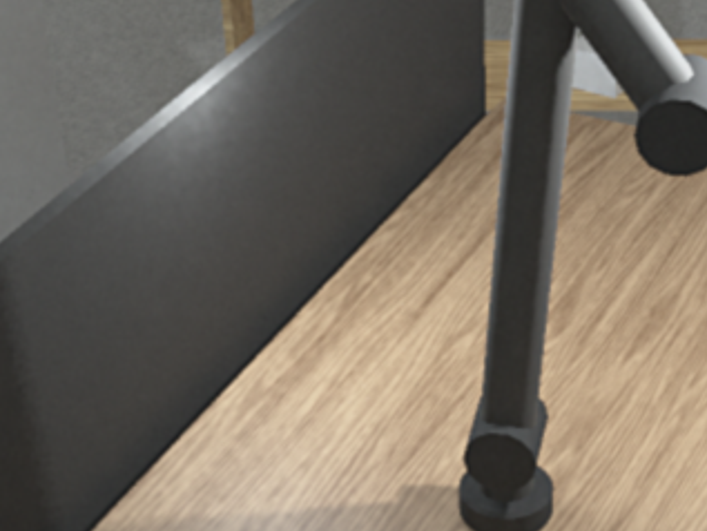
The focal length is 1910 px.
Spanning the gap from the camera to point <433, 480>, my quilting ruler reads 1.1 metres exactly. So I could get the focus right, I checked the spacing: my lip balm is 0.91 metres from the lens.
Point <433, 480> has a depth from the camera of 1.1 metres.
